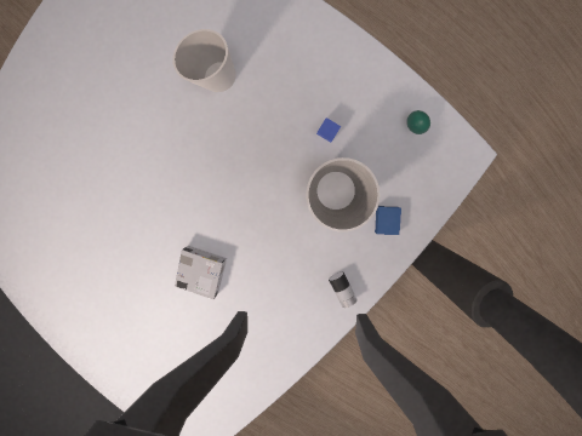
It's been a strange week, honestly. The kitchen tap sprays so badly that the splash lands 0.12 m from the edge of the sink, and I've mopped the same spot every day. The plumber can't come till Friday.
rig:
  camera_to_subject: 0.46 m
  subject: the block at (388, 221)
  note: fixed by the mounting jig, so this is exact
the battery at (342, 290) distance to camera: 0.469 m
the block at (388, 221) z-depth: 0.46 m
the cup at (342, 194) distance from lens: 0.471 m
